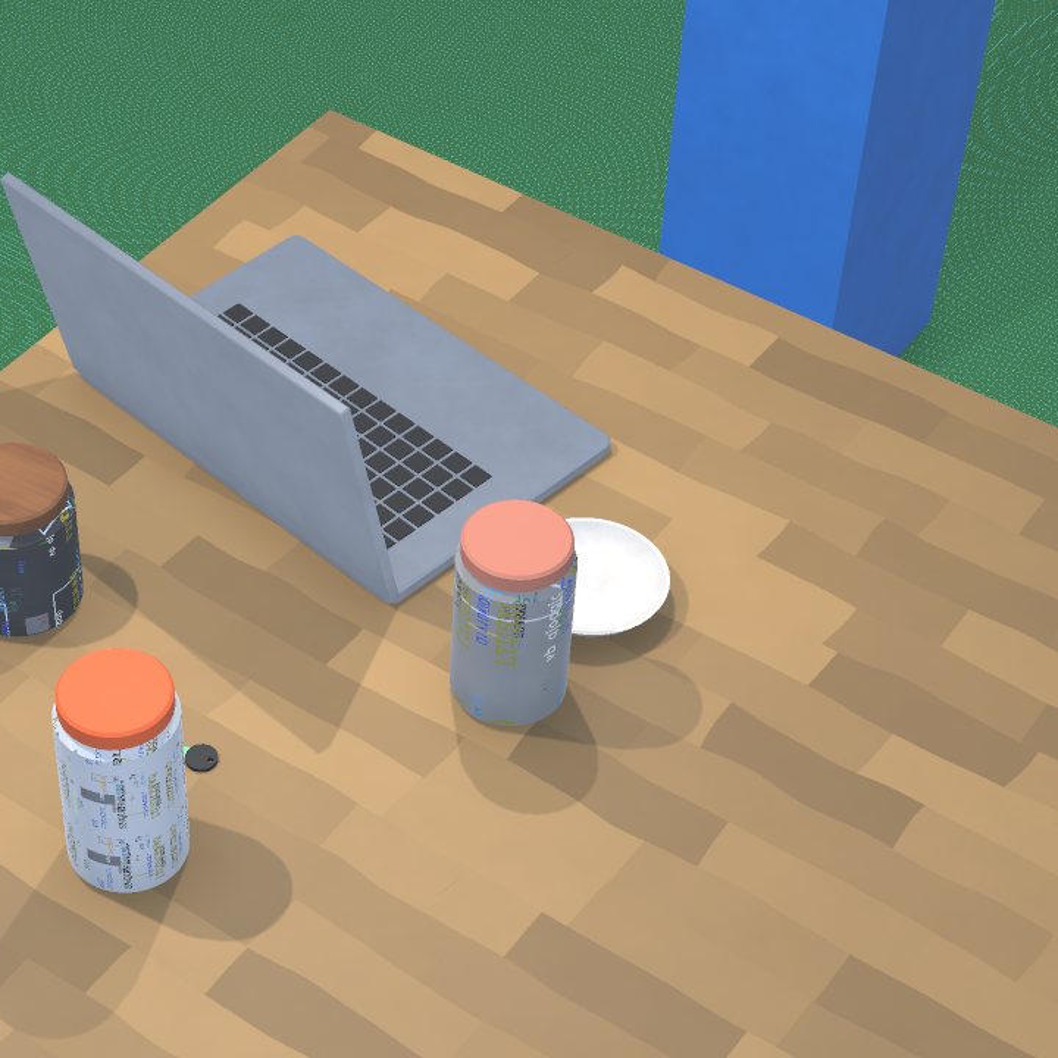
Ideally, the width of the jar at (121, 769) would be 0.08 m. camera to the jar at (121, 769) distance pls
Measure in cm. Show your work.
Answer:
Actual span: about 7.3 cm
Edges: (59, 777), (184, 763)
Apparent span = sqrt((184 - 59)^2 + (777 - 763)^2) = 126 px
Focal length: about 2630 px
Depth = focal length * actual span / apparent span = 2630 * 7.3 / 126 = 152.4 cm
